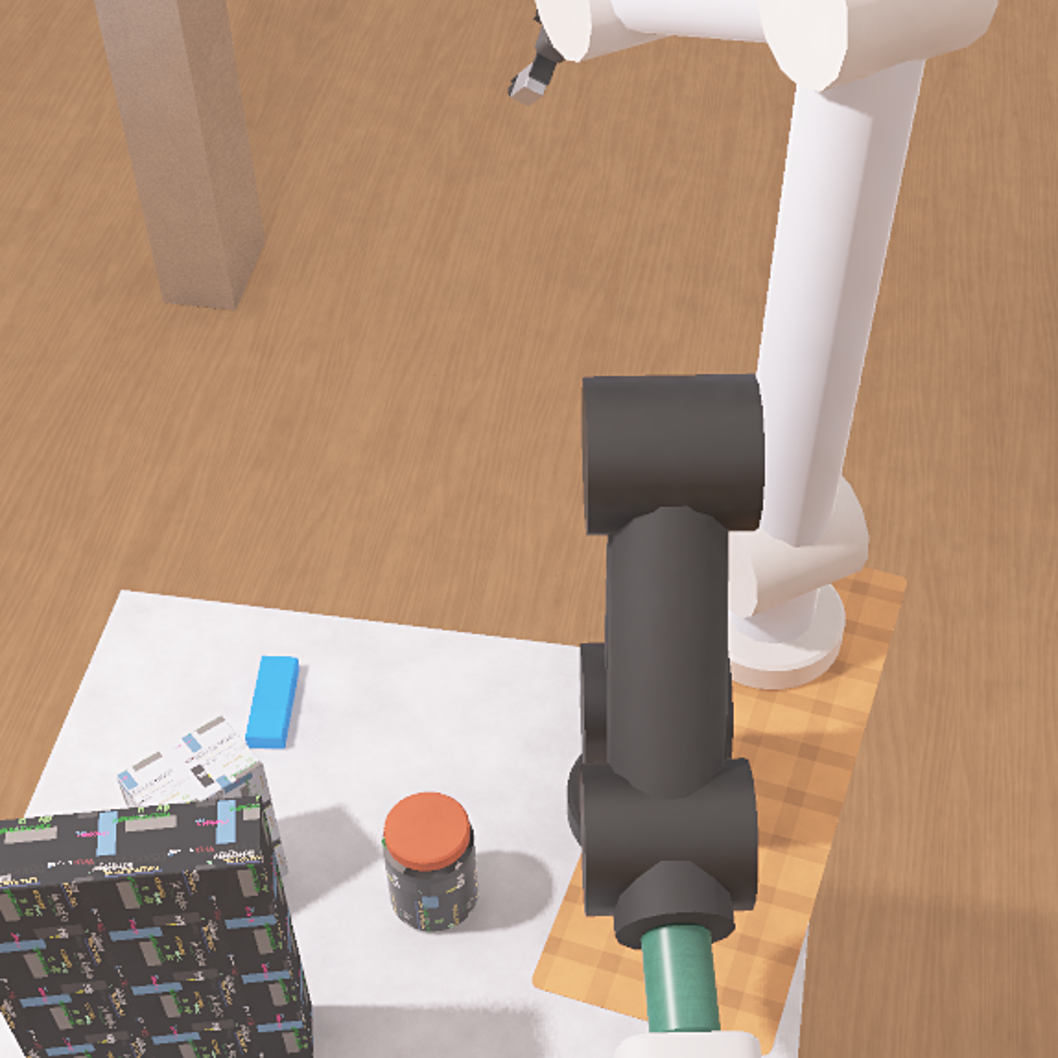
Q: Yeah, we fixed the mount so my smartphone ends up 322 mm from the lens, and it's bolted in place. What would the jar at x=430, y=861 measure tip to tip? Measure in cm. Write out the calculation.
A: Depth: about 139.1 cm
Edges: (424, 792), (435, 930)
Span in the image = sqrt((435 - 424)^2 + (930 - 792)^2) = 138 px
Focal length: about 1730 px
Actual span = depth * span in the image / focal length = 139.1 * 138 / 1730 = 11.1 cm
